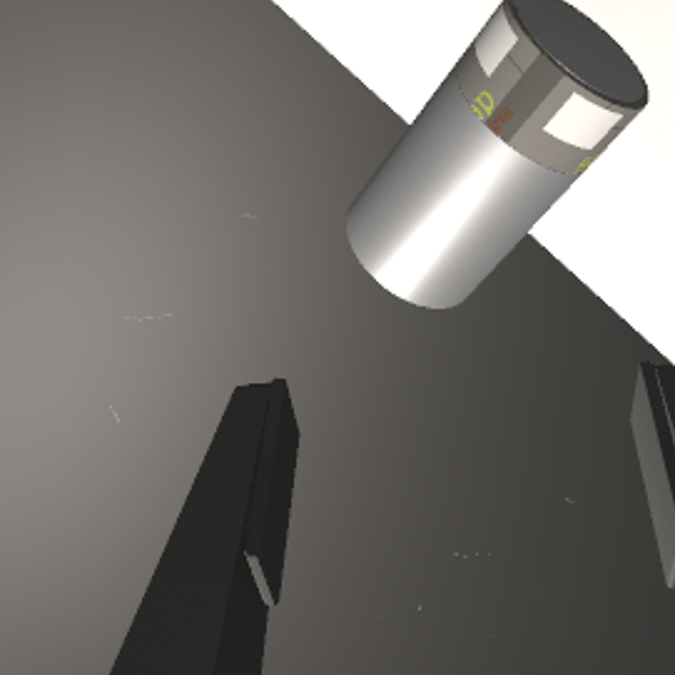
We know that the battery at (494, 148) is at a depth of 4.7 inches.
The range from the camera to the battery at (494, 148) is 4.7 inches.
